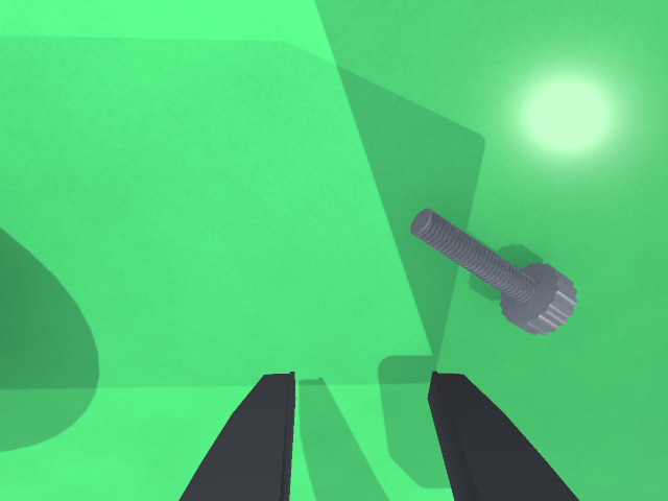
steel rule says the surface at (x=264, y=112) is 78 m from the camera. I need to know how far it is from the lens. I think there's been a mix-up: it looks like 78 mm, not 78 m.
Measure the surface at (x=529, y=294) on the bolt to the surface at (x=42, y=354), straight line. about 112 mm
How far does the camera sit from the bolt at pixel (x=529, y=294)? about 89 mm
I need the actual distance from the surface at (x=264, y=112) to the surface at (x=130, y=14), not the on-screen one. about 25 mm
